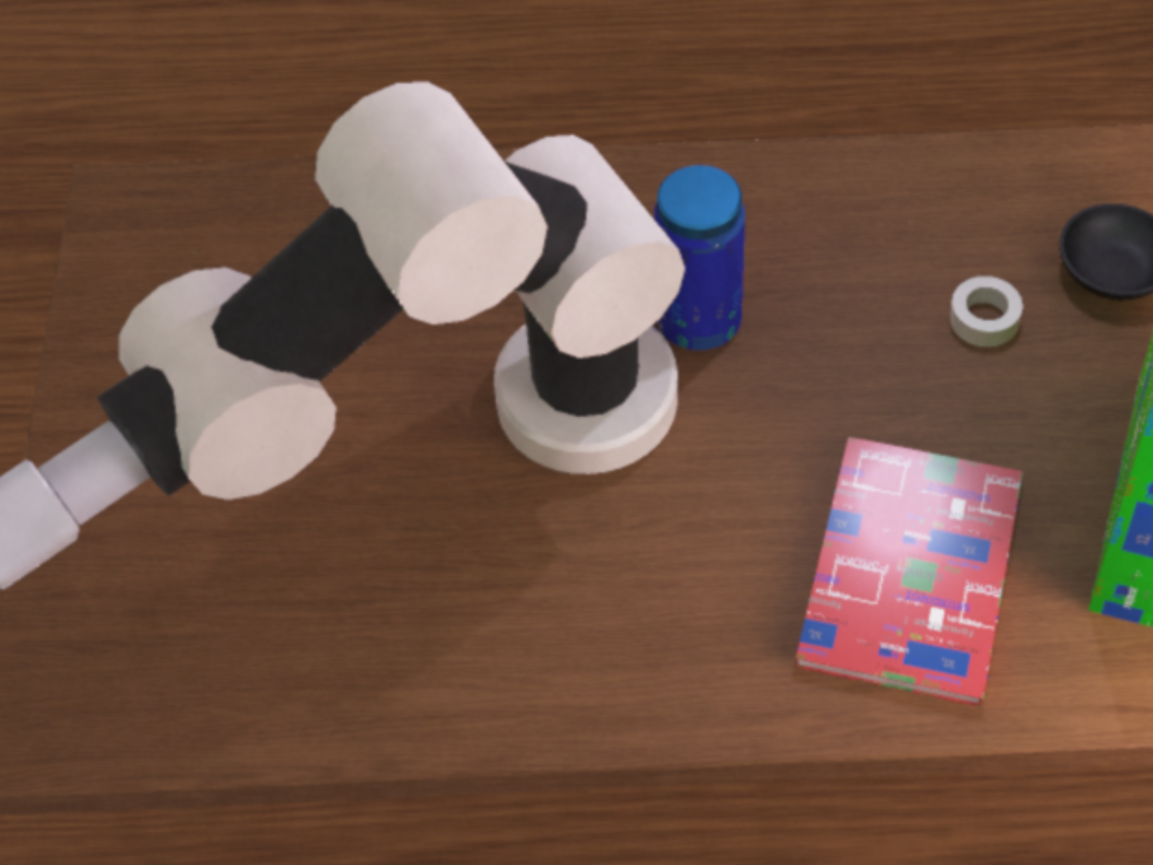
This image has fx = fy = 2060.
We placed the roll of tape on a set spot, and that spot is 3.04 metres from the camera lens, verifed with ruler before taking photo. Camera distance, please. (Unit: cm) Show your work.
Depth ~ 304.0 cm (your figure)
No estimate is needed, so the answer is 304.0 cm.
